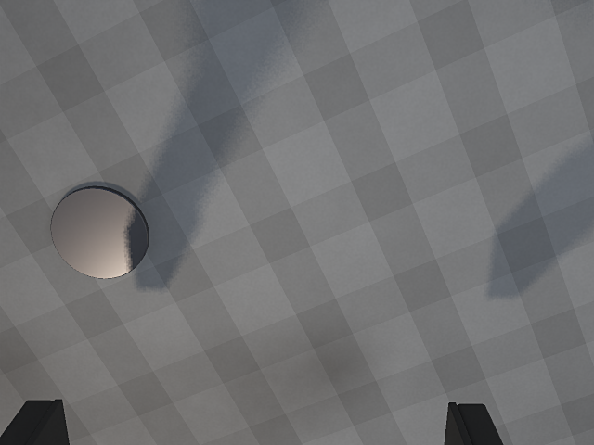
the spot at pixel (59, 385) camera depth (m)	0.17
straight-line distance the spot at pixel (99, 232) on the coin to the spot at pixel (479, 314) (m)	0.1
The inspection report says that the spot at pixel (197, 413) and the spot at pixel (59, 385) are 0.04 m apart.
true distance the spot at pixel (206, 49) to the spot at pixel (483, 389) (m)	0.12
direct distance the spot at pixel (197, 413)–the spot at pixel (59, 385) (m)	0.04
